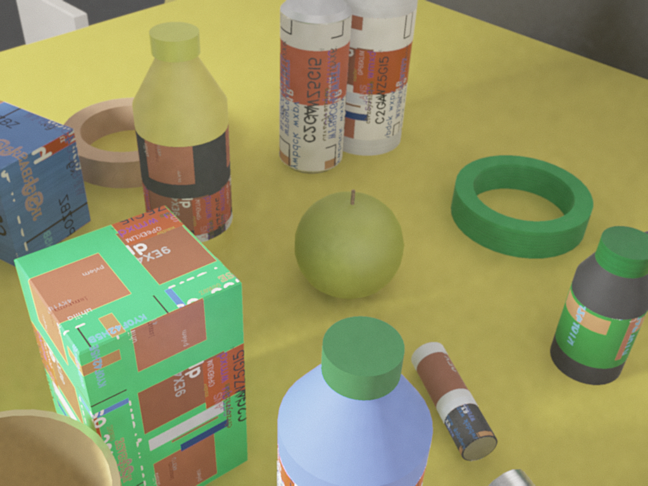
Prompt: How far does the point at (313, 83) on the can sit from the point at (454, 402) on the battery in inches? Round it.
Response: They're about 11 inches apart.

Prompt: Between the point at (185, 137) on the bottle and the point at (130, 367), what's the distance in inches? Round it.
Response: Around 8 inches, point to point.

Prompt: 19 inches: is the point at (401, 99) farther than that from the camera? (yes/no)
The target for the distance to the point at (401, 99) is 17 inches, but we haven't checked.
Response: yes

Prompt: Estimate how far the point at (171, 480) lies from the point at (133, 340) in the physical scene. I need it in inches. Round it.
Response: The distance is about 4 inches.

